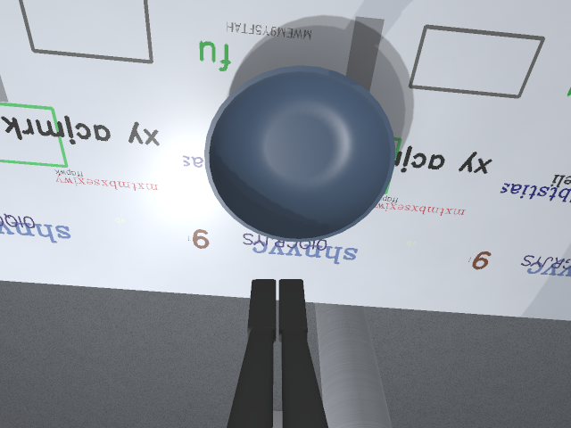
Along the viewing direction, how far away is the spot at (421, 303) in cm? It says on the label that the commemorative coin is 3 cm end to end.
35.1
